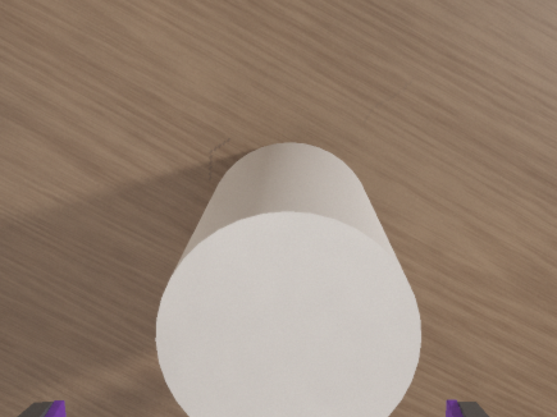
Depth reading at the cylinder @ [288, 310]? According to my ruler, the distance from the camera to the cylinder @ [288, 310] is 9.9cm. According to the information above, 9.9cm.
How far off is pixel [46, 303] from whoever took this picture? Depth: 17cm.
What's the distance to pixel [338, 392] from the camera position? It's 10.2cm away.
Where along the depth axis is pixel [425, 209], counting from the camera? It's 16.1cm away.
